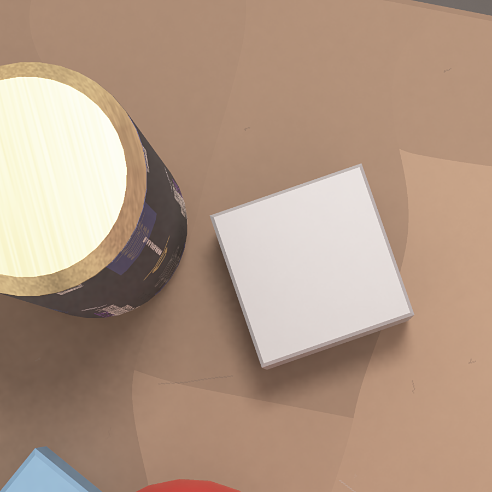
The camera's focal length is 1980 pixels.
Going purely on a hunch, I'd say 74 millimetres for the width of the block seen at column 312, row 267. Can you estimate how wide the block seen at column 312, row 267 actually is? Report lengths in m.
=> approximately 0.043 m
